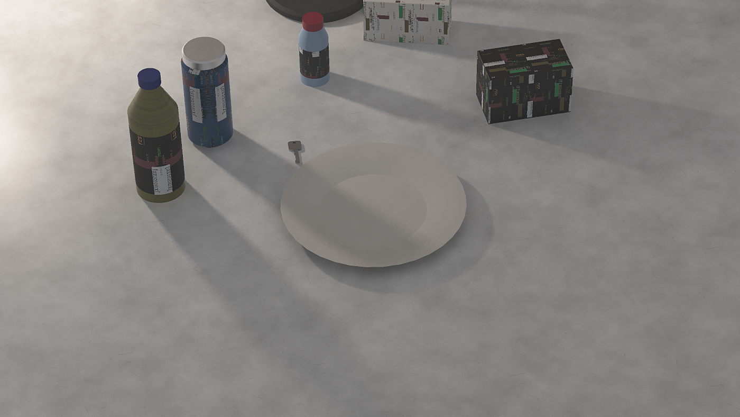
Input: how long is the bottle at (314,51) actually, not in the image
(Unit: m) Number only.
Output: 0.11
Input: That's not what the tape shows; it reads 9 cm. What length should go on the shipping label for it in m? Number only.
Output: 0.09
